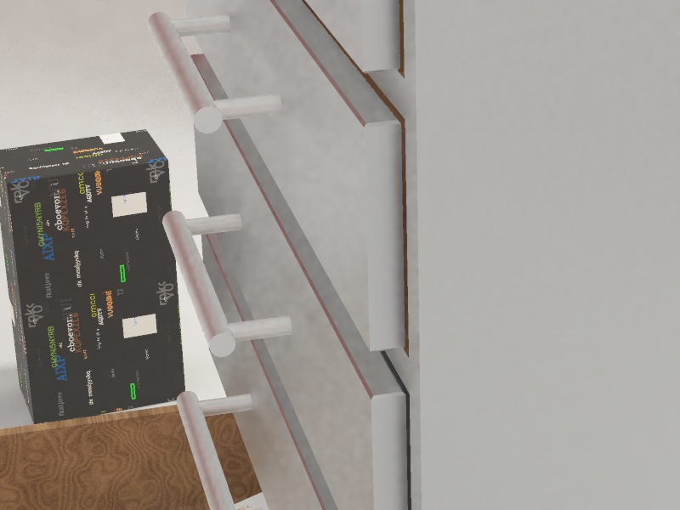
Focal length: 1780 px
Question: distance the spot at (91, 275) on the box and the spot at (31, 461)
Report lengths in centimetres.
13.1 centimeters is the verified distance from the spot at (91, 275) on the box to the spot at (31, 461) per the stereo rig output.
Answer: 13.1 centimeters

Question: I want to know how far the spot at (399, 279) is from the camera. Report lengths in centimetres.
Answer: 45 centimeters

